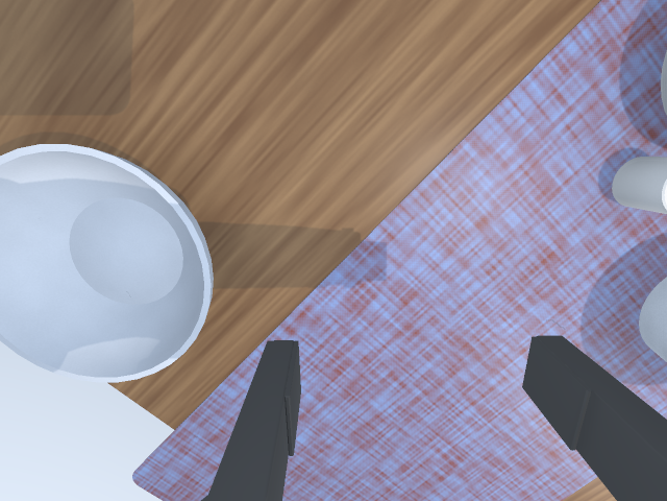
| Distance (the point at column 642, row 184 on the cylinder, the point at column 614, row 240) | 4 centimetres |
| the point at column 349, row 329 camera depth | 21 centimetres |
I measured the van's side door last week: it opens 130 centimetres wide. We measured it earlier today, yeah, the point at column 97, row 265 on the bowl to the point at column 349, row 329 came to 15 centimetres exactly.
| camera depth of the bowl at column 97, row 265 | 19 centimetres |
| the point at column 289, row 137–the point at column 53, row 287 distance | 15 centimetres |
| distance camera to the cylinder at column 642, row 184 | 17 centimetres |
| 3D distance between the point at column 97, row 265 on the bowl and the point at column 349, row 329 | 15 centimetres |
